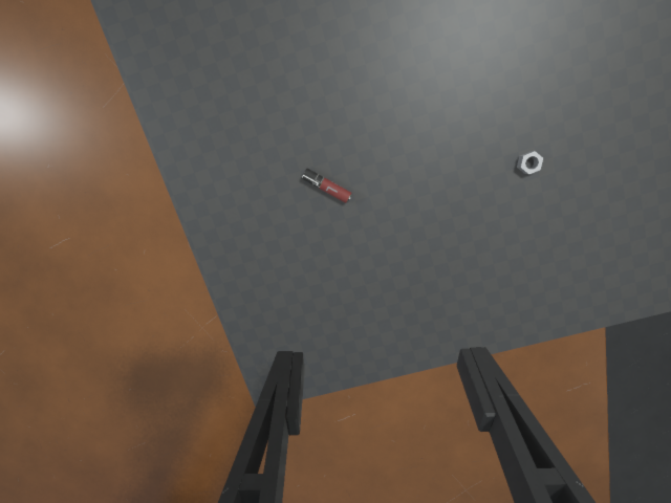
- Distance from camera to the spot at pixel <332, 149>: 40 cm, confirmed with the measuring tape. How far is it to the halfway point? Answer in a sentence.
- It works out to 20 cm.
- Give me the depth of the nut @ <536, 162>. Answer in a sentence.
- The depth is 38.8 cm.
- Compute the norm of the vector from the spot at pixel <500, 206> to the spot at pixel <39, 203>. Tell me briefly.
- 52.9 cm
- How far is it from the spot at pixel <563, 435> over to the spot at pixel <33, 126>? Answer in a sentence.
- It comes to 73.3 cm.
